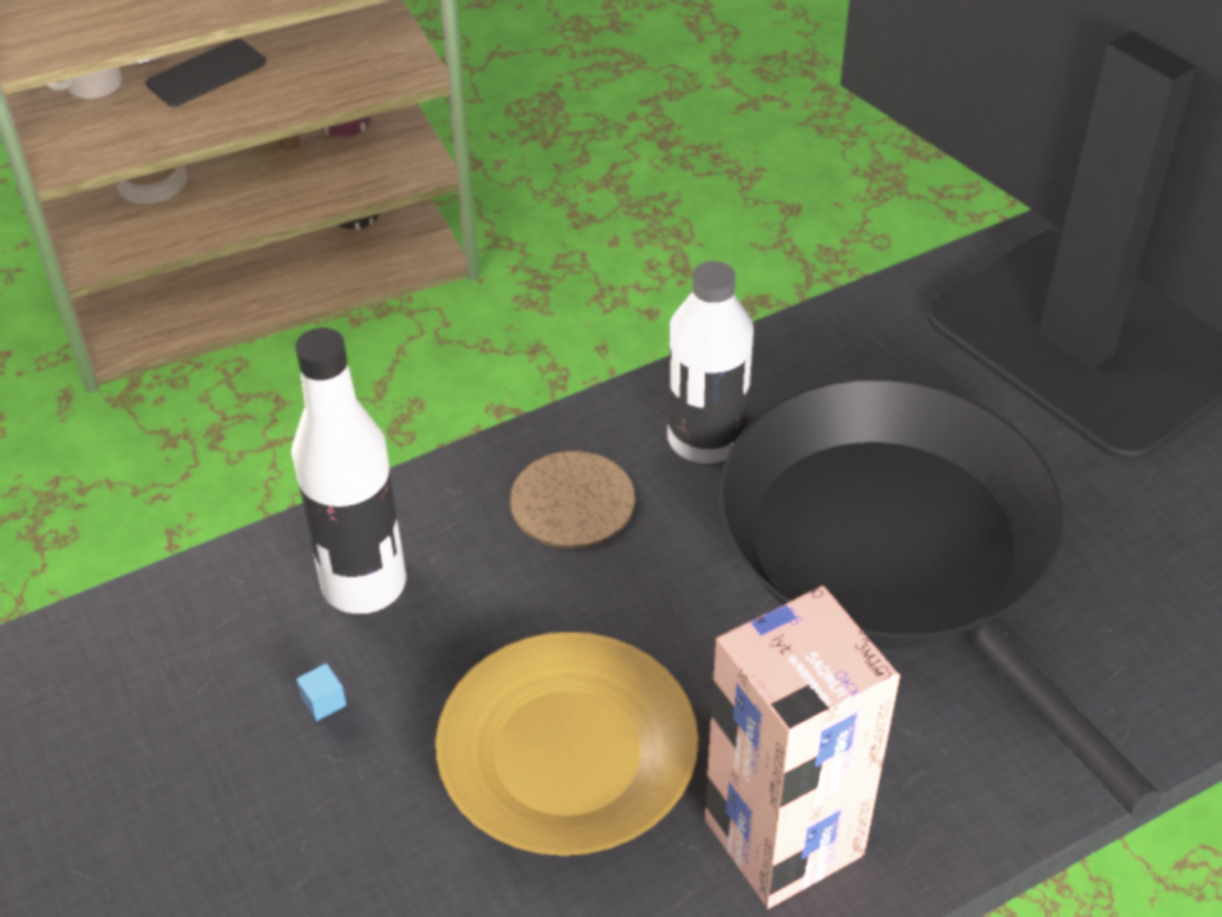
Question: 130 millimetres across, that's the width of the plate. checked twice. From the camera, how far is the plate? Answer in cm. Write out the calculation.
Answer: Real size ≈ 13.0 cm, as given
Edge pixels: (437, 744), (697, 744)
Size in pixels = 697 - 437 = 260 px
Focal length ≈ 1730 px
Distance from the camera = focal length × real size / size in pixels = 1730 × 13.0 / 260 = 86.5 cm
